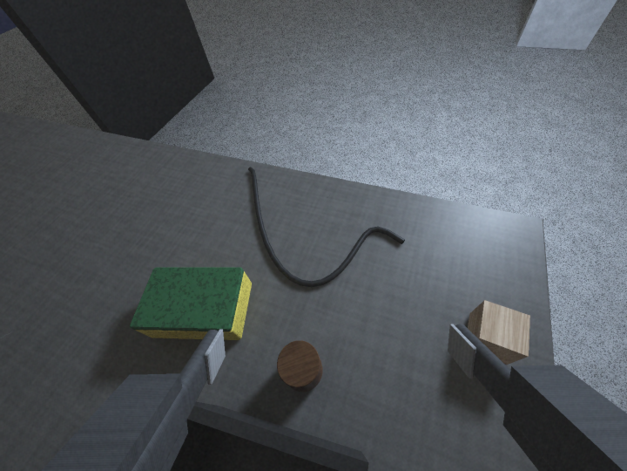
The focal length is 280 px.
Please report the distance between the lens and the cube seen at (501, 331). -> The depth is 19.9 centimetres.
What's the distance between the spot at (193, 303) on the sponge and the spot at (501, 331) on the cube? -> It's about 23.7 centimetres.
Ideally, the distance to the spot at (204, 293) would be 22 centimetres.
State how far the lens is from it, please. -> That's 23.5 centimetres.
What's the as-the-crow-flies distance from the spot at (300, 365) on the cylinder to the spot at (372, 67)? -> Around 209.6 centimetres.
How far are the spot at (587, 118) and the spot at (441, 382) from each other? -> Somewhere around 184.9 centimetres.
